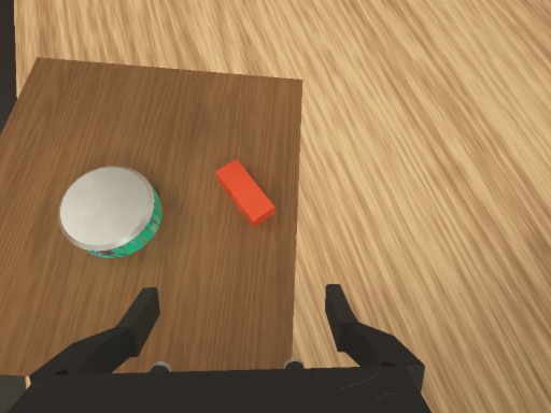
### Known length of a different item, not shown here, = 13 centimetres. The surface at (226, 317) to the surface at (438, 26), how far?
roughly 47.9 centimetres

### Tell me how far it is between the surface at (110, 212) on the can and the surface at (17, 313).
It's about 12.1 centimetres.

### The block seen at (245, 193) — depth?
Estimated at 32.1 centimetres.

